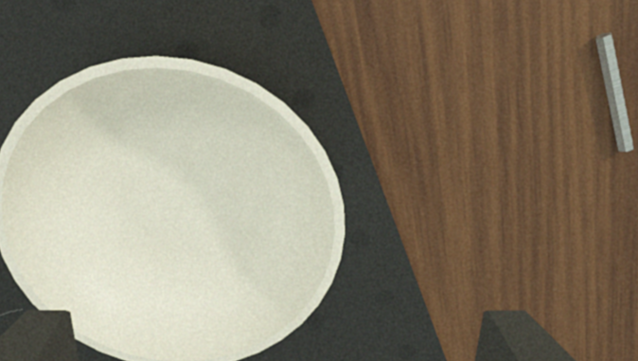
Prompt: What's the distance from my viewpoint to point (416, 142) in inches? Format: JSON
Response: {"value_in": 7.4}

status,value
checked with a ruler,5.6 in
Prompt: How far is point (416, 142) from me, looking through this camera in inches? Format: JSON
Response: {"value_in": 5.6}

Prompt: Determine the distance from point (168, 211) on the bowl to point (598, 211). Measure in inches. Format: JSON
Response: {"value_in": 4.7}

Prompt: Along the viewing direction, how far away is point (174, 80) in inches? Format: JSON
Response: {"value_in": 4.7}

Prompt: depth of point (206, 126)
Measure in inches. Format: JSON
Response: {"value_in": 5.2}

